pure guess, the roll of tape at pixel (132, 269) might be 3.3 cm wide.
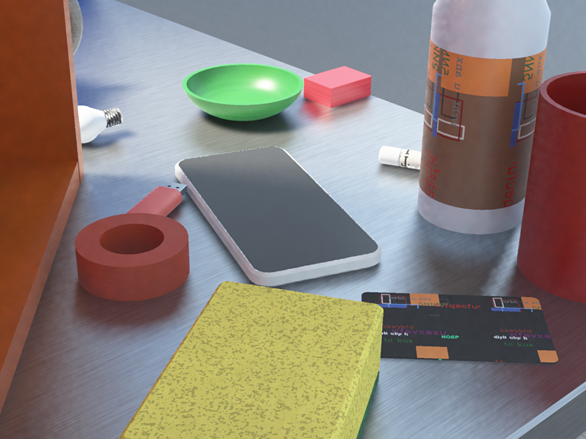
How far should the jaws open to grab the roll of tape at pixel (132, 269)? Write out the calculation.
Depth: about 48.6 cm
Edges: (77, 262), (188, 251)
Apparent span = sqrt((188 - 77)^2 + (262 - 251)^2) = 112 px
Focal length: about 990 px
Actual span = depth * apparent span / focal length = 48.6 * 112 / 990 = 5.5 cm
